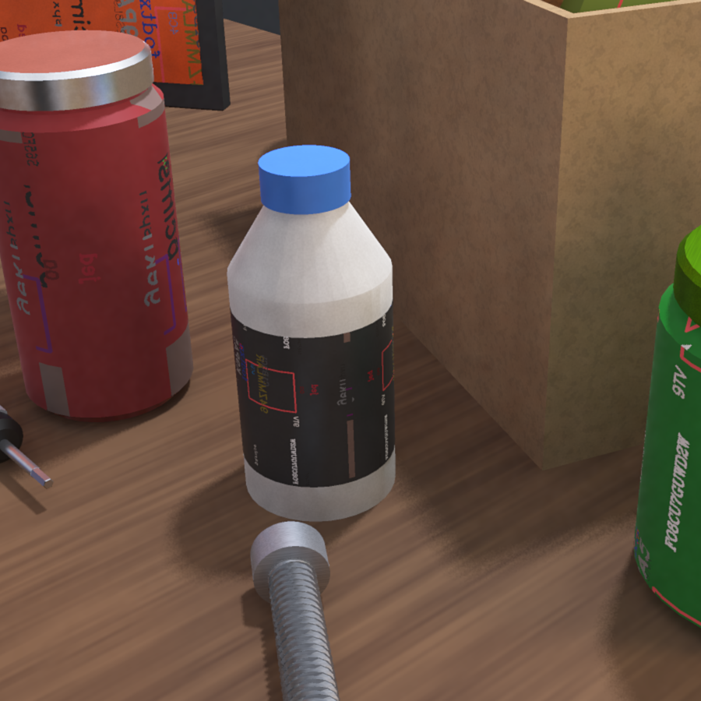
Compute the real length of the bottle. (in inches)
5.2 in
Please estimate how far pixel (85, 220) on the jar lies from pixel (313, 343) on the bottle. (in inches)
4.3 in
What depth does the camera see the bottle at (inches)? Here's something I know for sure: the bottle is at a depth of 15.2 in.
15.2 in
